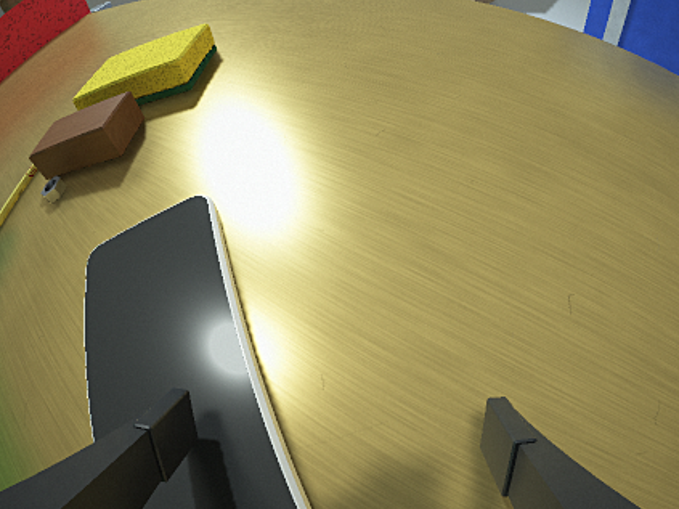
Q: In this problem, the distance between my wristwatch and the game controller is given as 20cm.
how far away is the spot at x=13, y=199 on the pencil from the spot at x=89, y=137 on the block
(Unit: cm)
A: Straight line: 10.5 centimetres.
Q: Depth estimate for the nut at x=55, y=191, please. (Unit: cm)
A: The nut at x=55, y=191 sits about 19.3 centimetres away.
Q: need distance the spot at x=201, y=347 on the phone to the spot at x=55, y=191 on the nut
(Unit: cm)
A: Around 17.7 centimetres, point to point.
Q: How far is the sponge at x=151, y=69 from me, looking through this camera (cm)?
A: The depth is 21.7 centimetres.
